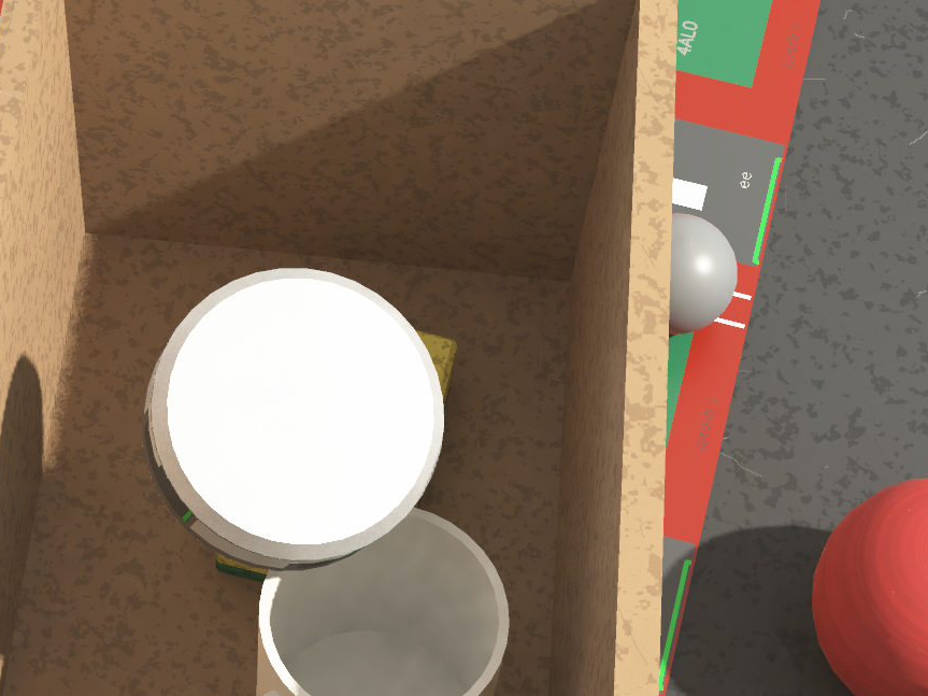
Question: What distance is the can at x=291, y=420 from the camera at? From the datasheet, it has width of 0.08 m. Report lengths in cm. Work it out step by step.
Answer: True size = 8.0 cm (given)
Edge pixels: (165, 349), (423, 493)
Size in pixels = sqrt((423 - 165)^2 + (493 - 349)^2) = 295 px
Focal length ≈ 2350 px
Depth = focal length * true size / size in pixels = 2350 * 8.0 / 295 = 63.7 cm
